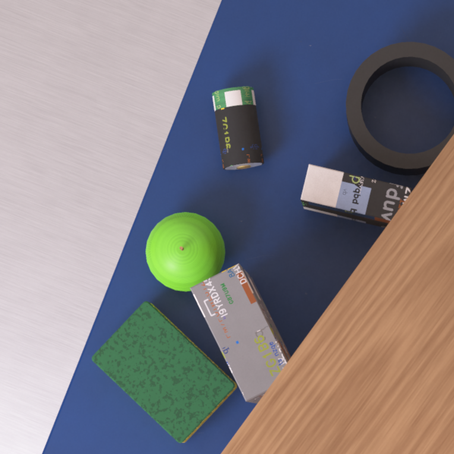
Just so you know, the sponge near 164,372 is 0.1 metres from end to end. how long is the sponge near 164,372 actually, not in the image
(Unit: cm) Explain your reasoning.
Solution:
Actual size = 10.0 cm, as given
There's nothing to calculate: the length is 10.0 cm.
